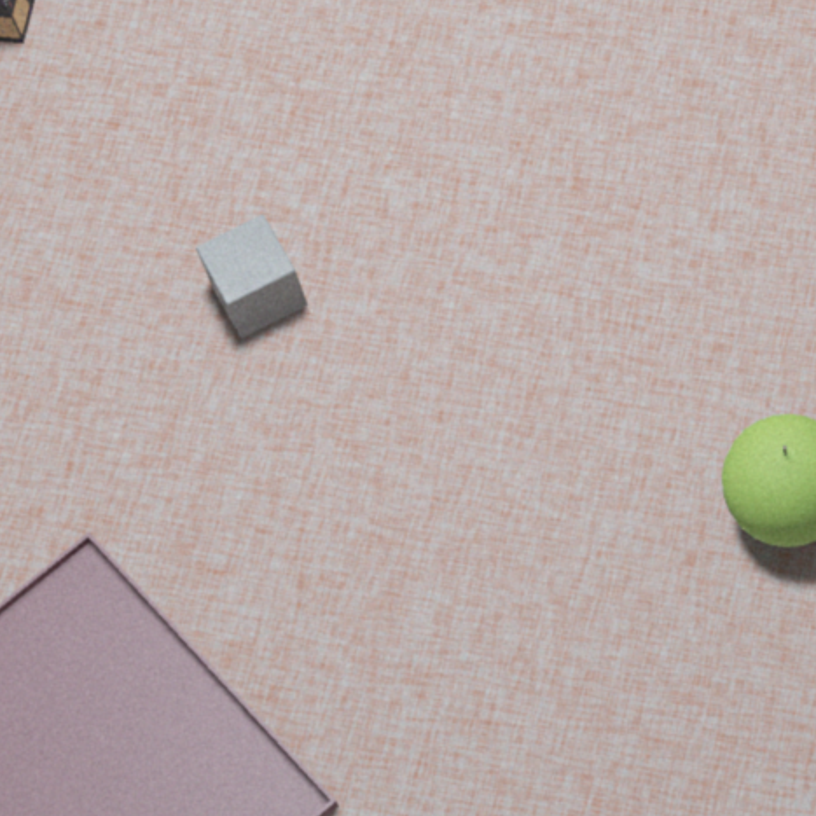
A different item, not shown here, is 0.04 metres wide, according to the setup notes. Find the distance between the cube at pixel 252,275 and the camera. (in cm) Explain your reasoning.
Physical span ≈ 4.7 cm
Edge pixels: (218, 293), (286, 258)
Apparent span = √((286 − 218)² + (293 − 258)²) = 76 px
Focal length ≈ 3220 px
Depth = focal length × physical span / apparent span = 3220 × 4.7 / 76 = 199.1 cm
